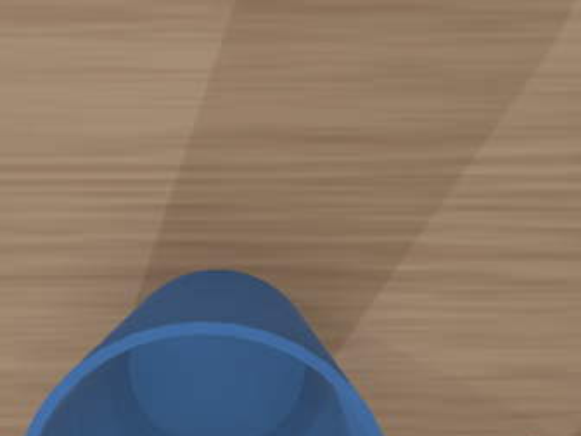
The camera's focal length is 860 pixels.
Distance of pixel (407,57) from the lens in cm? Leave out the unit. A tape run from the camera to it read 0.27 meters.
27
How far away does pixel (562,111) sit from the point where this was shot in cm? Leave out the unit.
27.7
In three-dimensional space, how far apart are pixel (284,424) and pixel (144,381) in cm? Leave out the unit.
4.9
